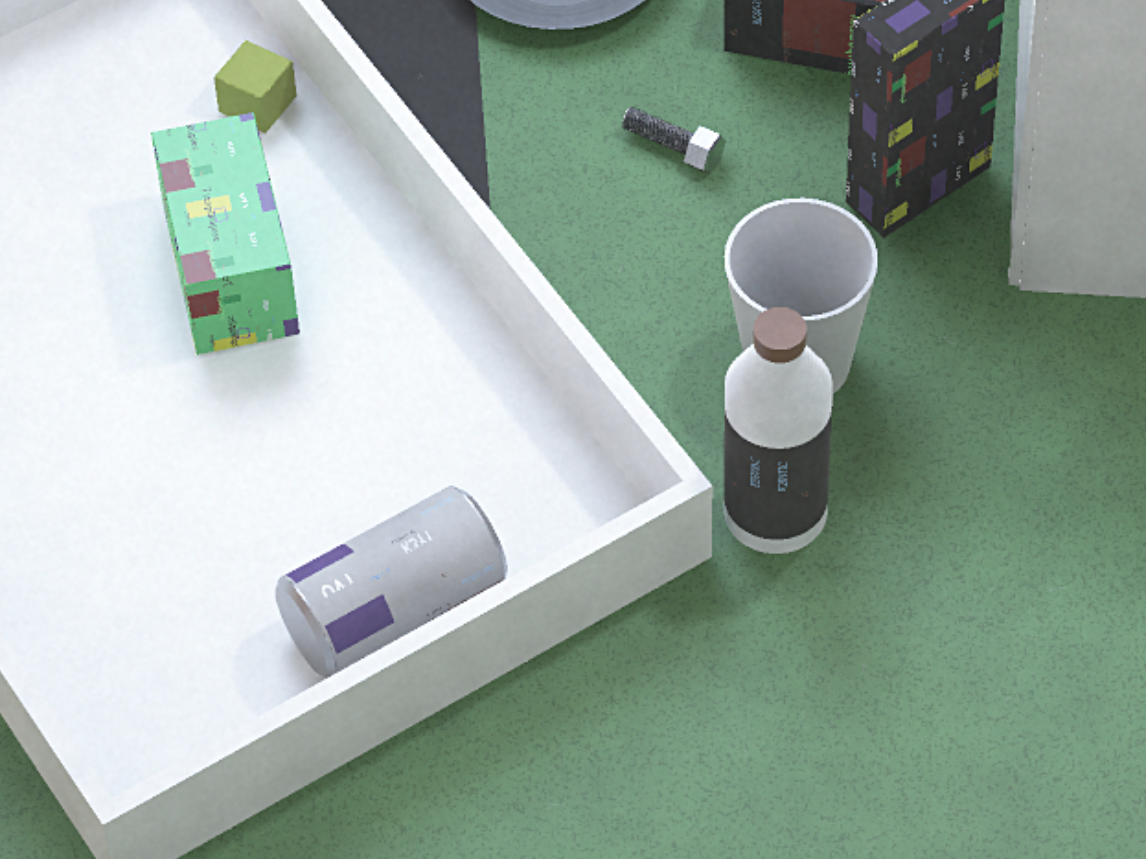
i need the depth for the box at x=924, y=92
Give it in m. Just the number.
2.58

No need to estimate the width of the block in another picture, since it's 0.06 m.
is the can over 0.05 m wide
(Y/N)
Y

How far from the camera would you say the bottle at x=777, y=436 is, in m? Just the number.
2.42

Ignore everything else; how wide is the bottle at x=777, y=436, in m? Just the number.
0.06

